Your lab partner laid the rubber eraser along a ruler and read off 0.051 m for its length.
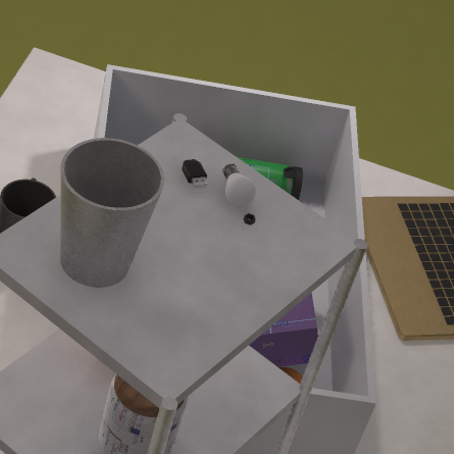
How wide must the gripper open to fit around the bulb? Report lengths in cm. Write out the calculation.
Distance: about 133.7 cm
Edges: (226, 195), (245, 176)
Apparent size = sqrt((245 - 226)^2 + (195 - 176)^2) = 27 px
Focal length: about 1440 px
Actual size = distance * apparent size / focal length = 133.7 * 27 / 1440 = 2.5 cm
